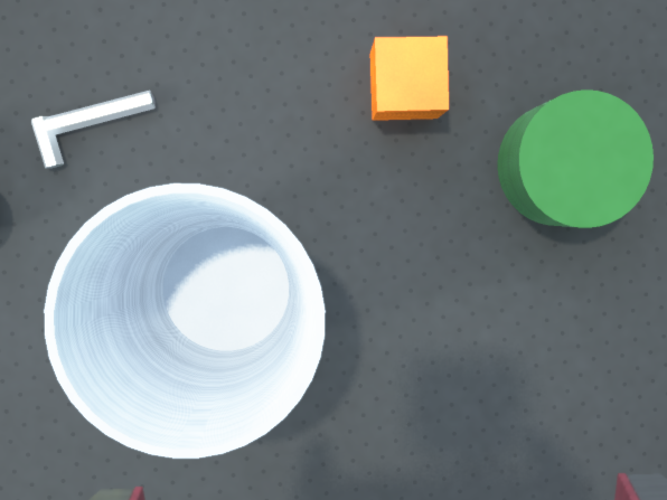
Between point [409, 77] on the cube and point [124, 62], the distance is 132 millimeters.
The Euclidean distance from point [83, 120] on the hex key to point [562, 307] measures 241 millimeters.
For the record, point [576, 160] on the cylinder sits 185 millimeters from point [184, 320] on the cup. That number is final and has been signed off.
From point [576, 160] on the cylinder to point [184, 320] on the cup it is 185 millimeters.
